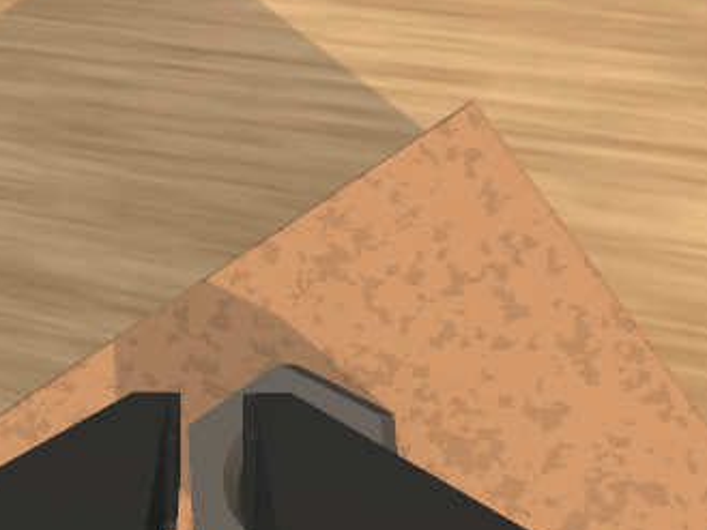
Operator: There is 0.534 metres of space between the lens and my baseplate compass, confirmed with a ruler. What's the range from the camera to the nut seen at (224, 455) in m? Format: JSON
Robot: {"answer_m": 0.179}
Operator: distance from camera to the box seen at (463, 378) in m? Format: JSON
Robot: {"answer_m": 0.192}
